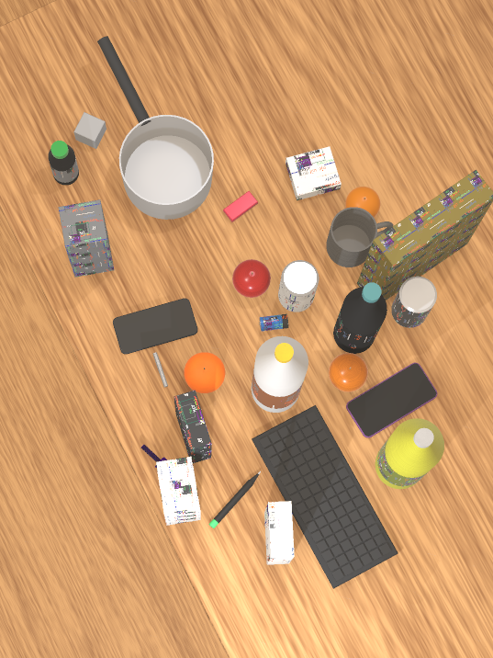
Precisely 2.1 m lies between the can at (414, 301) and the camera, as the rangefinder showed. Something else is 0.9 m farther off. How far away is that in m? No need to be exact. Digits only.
3
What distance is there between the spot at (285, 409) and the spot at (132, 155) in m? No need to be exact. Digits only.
0.4
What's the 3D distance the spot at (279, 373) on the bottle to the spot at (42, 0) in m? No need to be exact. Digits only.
1.3
